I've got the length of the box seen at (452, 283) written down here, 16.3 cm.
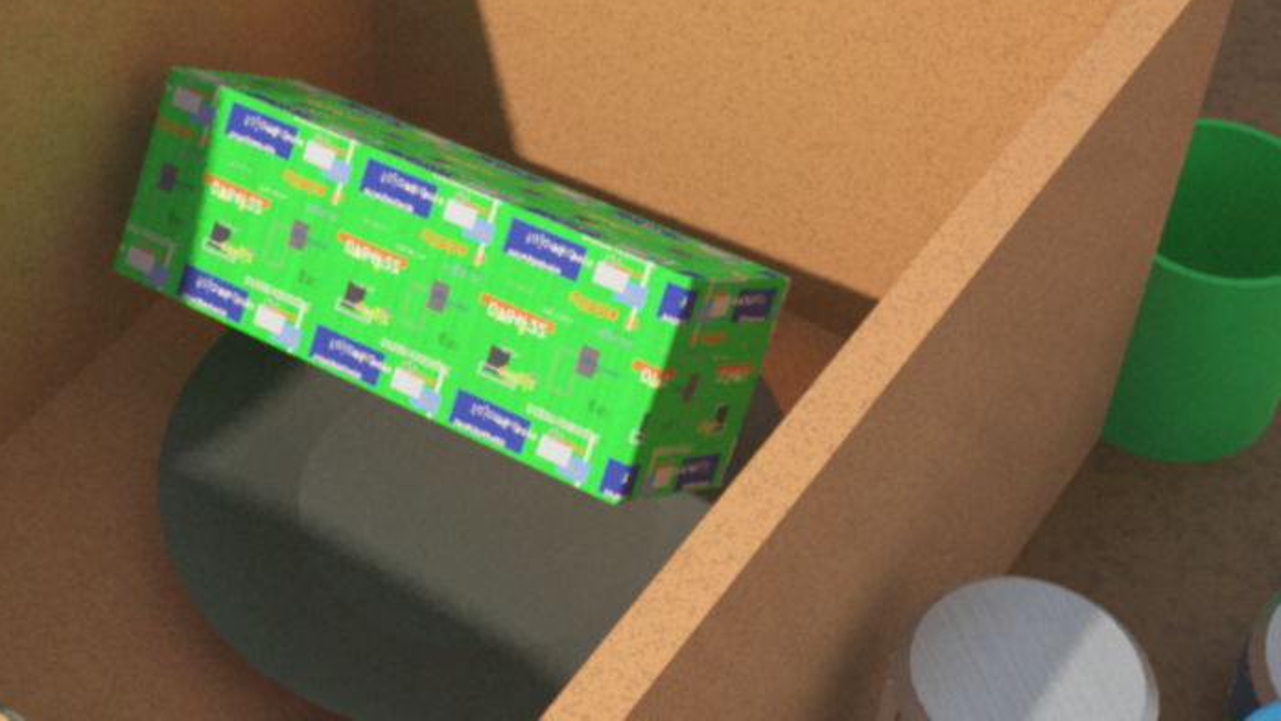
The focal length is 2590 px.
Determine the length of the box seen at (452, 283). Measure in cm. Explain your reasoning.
Physical size = 16.3 cm, as given
There's nothing to calculate: the length is 16.3 cm.
